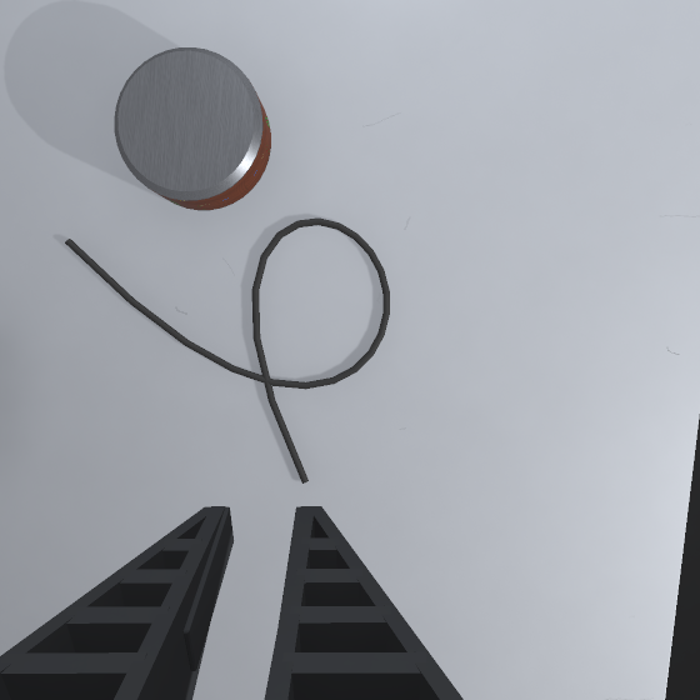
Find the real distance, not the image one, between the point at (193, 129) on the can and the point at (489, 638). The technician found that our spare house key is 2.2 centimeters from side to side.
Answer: 36 centimeters
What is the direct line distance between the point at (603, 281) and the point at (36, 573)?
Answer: 41.1 centimeters
